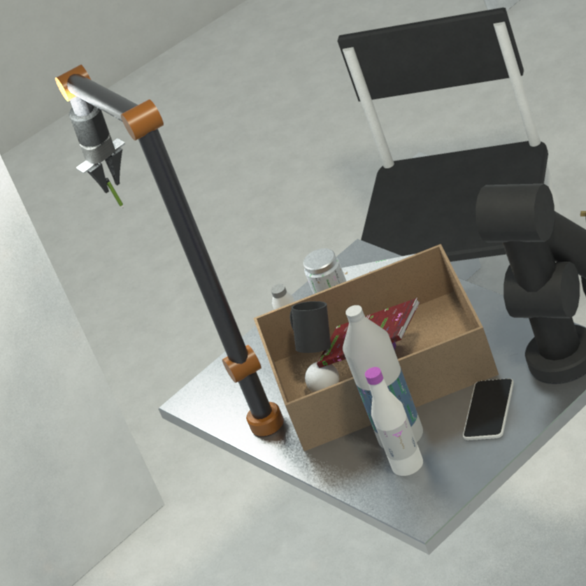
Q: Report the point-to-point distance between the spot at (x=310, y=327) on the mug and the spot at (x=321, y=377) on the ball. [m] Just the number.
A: 0.1
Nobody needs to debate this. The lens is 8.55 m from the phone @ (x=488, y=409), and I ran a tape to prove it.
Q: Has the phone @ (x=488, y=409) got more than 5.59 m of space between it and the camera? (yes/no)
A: Yes.
